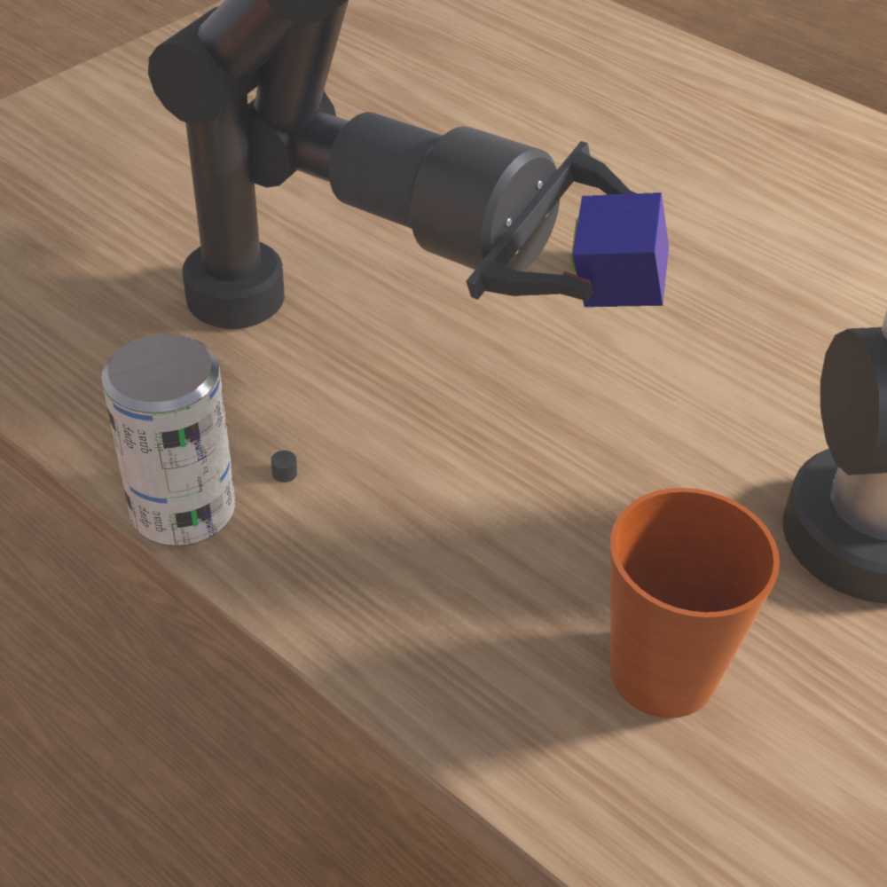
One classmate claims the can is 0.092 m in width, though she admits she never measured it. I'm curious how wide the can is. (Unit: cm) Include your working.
Distance from the camera ≈ 76.8 cm
Edges: (116, 450), (226, 428)
Apparent span = √((226 − 116)² + (450 − 428)²) = 112 px
Focal length ≈ 1320 px
Physical span = distance from the camera × apparent span / focal length = 76.8 × 112 / 1320 = 6.5 cm
